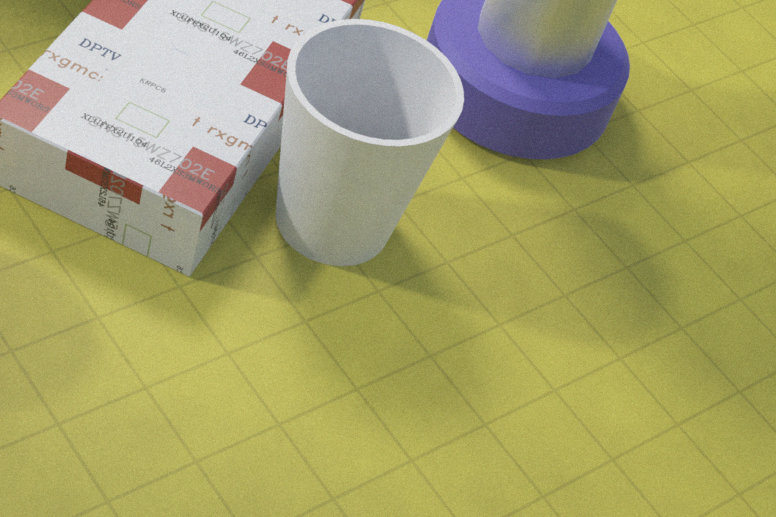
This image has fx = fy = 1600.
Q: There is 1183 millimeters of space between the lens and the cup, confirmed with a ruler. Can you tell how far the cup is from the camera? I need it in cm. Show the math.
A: Distance = 118.3 cm (as stated)
There's nothing to calculate: the depth is 118.3 cm.
